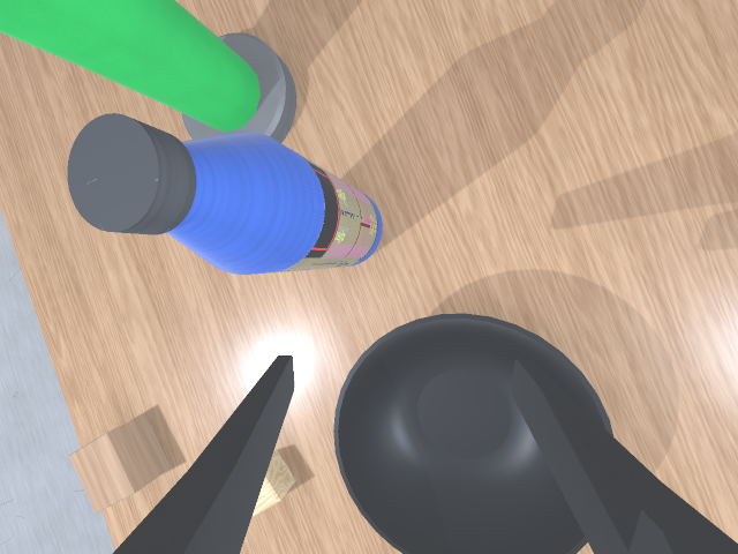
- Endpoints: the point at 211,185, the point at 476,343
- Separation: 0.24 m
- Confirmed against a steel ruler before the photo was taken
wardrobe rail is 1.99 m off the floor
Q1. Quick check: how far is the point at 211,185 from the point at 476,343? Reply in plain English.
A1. 0.24 m

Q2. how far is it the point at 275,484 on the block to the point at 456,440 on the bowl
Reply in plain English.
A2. I get 0.18 m.

